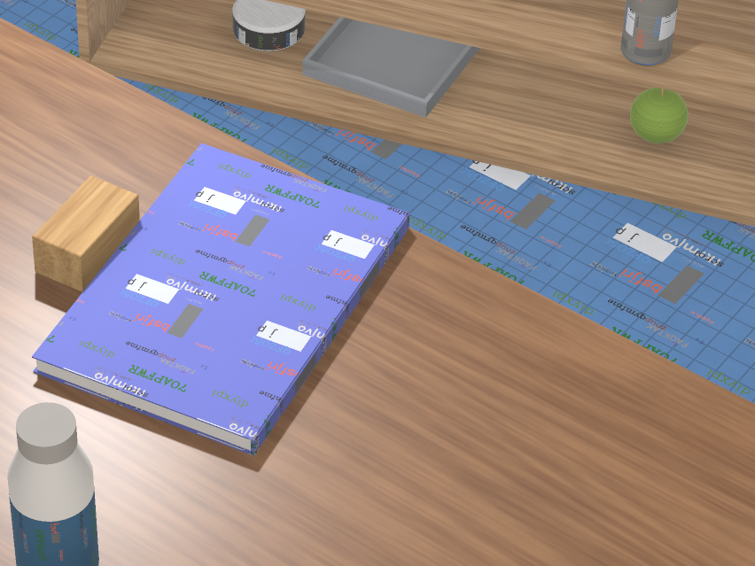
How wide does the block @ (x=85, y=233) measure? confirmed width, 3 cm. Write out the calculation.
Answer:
Physical size ≈ 3.0 cm (your figure)
So the width is 3.0 cm.
